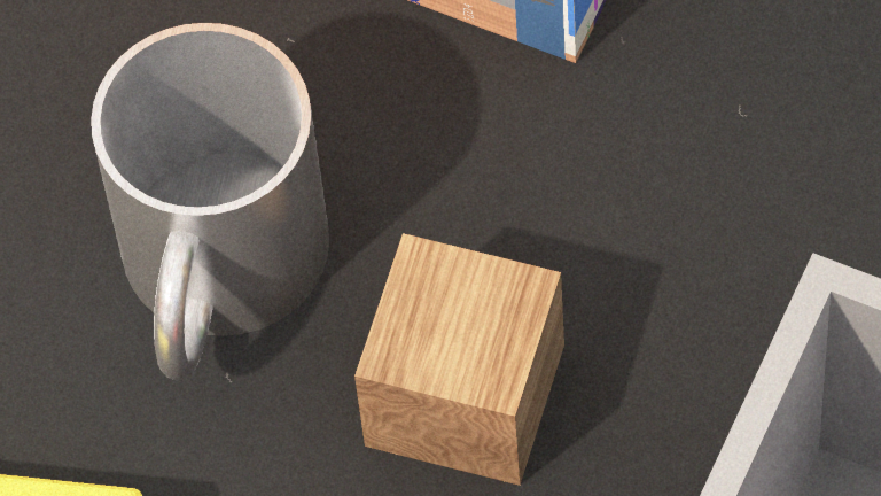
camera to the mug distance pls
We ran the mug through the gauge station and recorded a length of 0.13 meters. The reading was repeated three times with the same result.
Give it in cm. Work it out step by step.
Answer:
Real size = 13.0 cm (as stated)
Endpoints: (178, 27), (252, 330)
Apparent size = √((252 - 178)² + (330 - 27)²) = 312 px
Focal length ≈ 4480 px
Depth = focal length × real size / apparent size = 4480 × 13.0 / 312 = 186.7 cm
